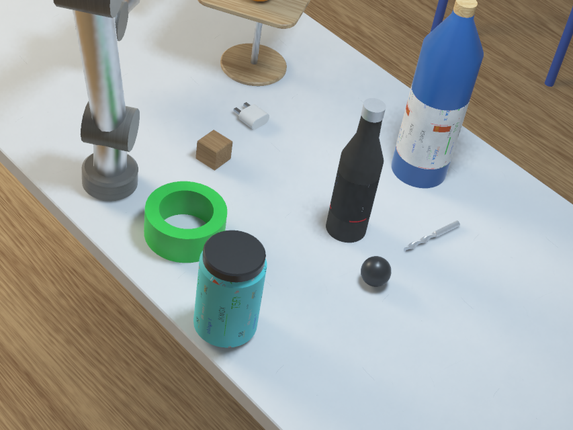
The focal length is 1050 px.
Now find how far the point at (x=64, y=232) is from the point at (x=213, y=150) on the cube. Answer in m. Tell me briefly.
About 1 m.
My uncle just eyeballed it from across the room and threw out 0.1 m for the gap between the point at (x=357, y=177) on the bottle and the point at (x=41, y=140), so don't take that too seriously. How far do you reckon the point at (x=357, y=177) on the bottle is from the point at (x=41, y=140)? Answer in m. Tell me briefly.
0.5 m
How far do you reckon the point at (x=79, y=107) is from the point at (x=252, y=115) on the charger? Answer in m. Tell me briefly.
Close to 0.3 m.
